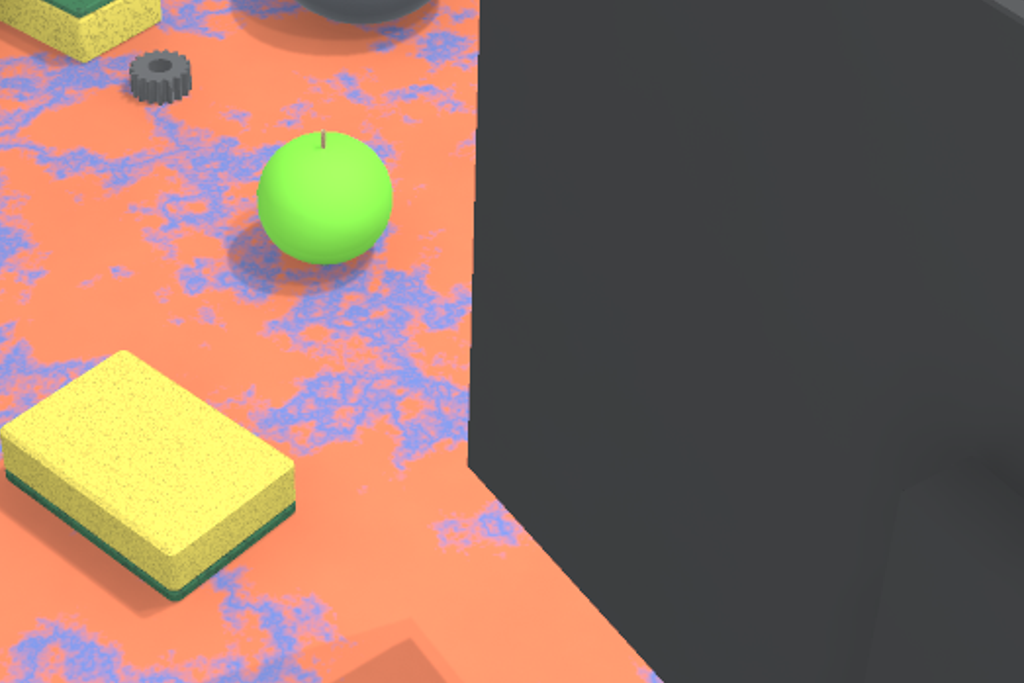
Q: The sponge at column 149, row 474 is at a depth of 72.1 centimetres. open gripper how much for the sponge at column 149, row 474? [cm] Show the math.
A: Depth = 72.1 cm (your figure)
Endpoints: (93, 543), (200, 399)
Size in pixels = √((200 - 93)² + (543 - 399)²) = 179 px
Focal length ≈ 2020 px
Real size = depth · size in pixels / focal length = 72.1 · 179 / 2020 = 6.4 cm
